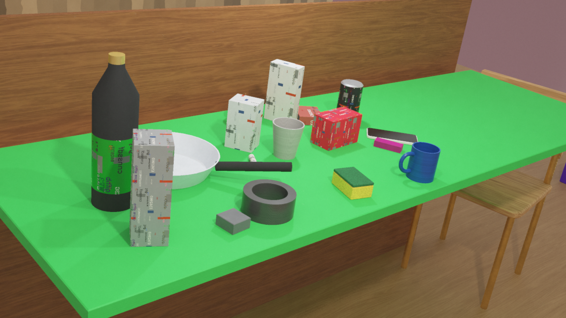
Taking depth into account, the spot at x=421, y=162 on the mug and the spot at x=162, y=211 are 69.6 centimetres apart.
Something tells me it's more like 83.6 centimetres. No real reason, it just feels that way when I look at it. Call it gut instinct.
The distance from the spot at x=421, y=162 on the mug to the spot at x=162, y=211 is 69.6 centimetres.
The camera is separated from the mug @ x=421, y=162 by 159 centimetres.
